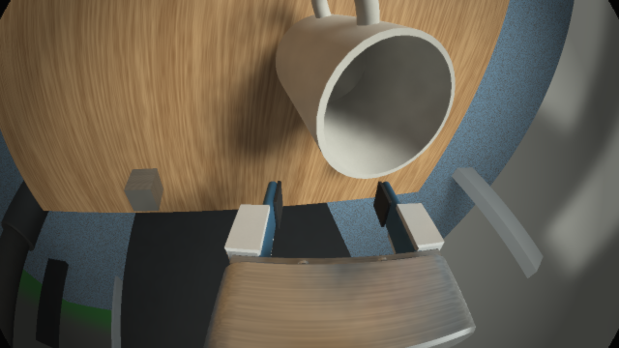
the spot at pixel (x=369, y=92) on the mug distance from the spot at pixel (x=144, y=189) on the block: 8.2 in
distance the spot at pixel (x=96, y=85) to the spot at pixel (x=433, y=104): 9.5 in
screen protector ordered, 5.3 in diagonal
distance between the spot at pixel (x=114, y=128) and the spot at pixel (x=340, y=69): 7.4 in
